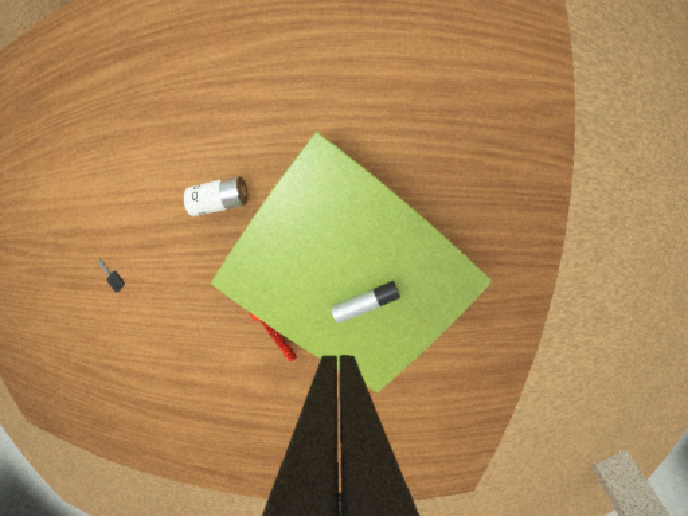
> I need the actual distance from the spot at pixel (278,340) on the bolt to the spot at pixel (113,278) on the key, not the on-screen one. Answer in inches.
8
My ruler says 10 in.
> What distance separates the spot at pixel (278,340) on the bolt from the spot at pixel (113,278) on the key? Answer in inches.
10
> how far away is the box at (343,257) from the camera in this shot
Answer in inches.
11
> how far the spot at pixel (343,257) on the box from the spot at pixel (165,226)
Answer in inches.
9
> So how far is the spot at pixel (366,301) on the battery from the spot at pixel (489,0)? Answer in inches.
14
